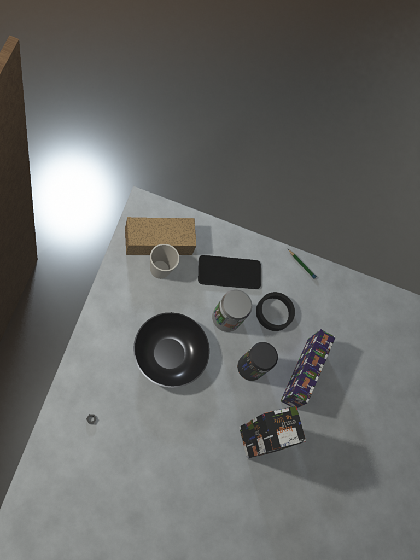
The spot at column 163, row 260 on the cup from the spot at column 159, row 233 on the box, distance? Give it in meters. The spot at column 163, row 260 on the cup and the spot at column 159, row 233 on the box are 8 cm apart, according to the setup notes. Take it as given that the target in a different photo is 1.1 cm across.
0.08 m
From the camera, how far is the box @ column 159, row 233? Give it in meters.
That's 1.76 m.
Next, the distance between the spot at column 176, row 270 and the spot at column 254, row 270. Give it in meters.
0.21 m
